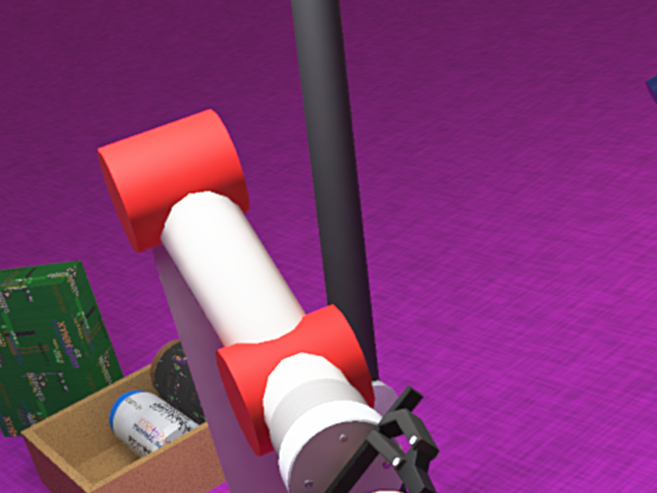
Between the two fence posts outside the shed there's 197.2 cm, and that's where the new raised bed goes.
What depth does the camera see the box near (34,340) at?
159.9 cm

